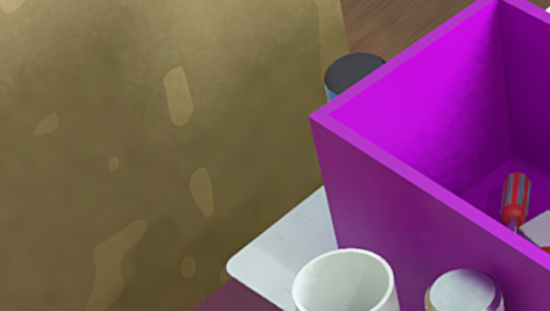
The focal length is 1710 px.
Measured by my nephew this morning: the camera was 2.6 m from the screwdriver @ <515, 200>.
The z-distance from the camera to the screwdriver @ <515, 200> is 2.6 m.
